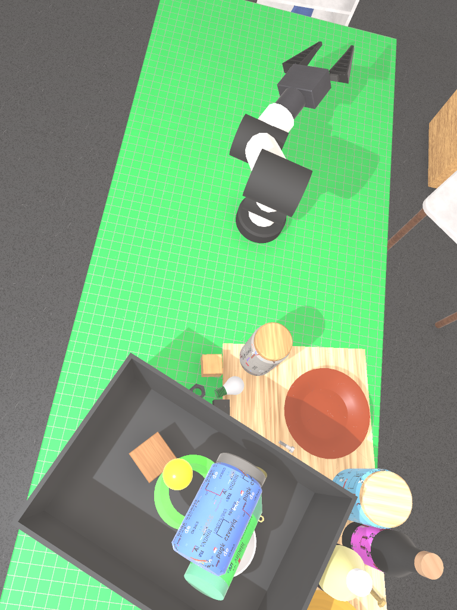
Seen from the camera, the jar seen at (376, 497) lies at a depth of 72.5 centimetres.
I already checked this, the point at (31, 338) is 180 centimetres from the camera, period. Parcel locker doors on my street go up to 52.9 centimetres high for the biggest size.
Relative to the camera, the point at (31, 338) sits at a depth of 180 centimetres.
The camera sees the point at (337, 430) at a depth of 89.6 centimetres.
